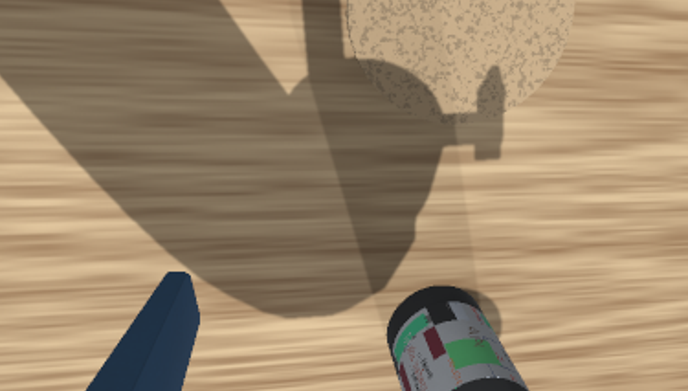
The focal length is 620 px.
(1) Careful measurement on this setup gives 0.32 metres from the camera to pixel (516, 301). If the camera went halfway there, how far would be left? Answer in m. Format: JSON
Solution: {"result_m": 0.16}
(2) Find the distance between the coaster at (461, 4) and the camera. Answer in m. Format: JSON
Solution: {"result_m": 0.253}
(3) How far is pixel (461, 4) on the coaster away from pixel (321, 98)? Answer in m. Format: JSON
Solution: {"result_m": 0.072}
